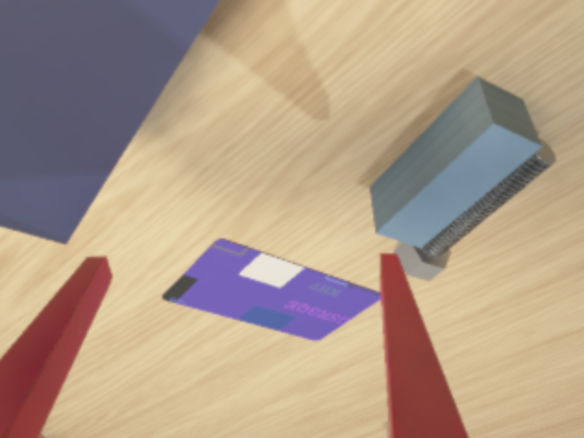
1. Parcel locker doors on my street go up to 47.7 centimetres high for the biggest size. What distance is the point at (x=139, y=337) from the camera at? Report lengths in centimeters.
29.8 centimetres
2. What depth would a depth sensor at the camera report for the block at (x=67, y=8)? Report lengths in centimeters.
10.1 centimetres
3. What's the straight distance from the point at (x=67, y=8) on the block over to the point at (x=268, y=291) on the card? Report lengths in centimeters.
18 centimetres
